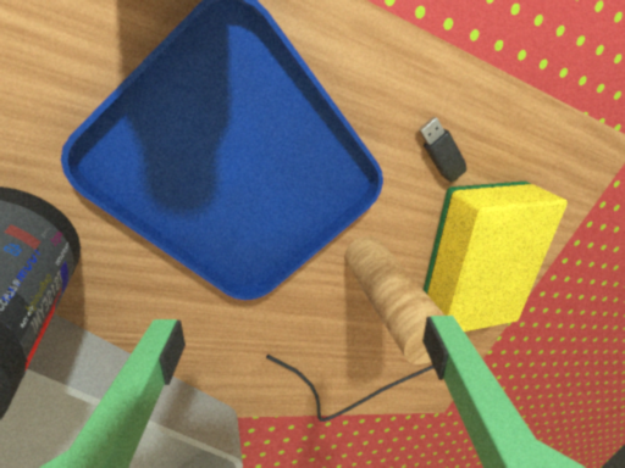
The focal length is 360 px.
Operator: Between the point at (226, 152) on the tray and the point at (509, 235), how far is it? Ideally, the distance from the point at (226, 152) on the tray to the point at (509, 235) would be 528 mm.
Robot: 188 mm
